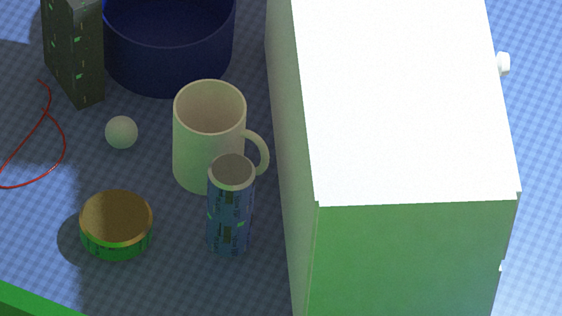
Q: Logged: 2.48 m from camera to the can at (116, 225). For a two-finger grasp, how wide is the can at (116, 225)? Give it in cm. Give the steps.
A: Distance = 248.0 cm (as stated)
Edge pixels: (79, 224), (152, 224)
Size in pixels = 152 − 79 = 73 px
Focal length ≈ 1930 px
Real size = distance × size in pixels / focal length = 248.0 × 73 / 1930 = 9.4 cm
